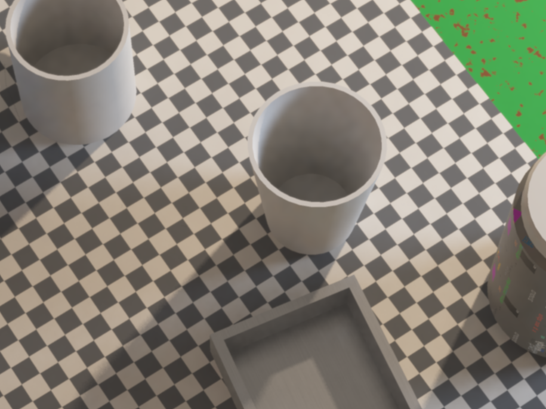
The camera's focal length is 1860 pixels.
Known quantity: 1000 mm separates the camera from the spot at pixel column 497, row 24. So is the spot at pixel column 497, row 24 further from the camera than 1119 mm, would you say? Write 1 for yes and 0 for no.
0
